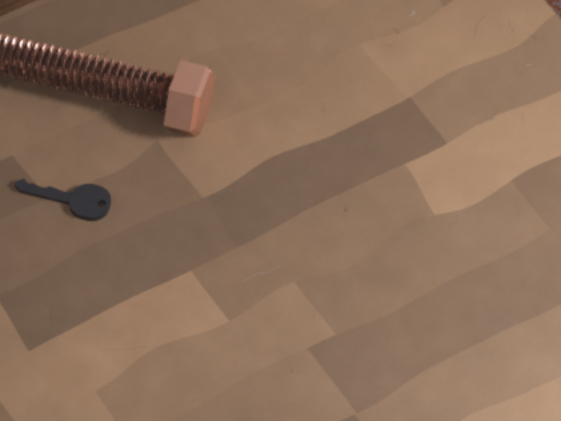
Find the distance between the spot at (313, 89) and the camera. 128.4 cm
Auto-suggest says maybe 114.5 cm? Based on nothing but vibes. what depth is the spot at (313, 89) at 128.4 cm
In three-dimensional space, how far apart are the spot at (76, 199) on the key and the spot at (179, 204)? 4.7 cm
